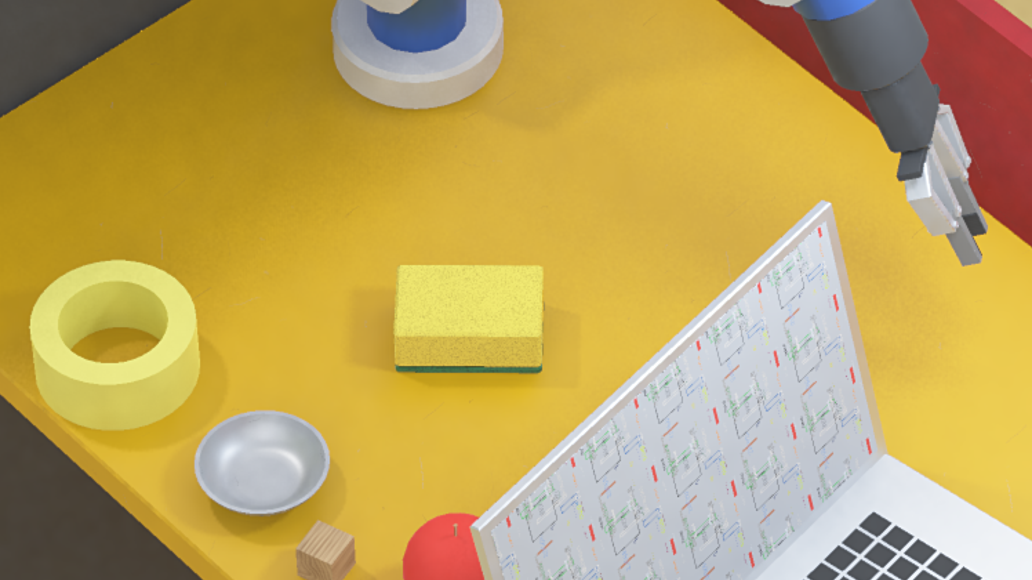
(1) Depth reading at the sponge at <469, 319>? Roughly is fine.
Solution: 4.2 m
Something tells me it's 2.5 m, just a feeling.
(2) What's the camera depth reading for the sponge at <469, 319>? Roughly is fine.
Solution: 4.2 m
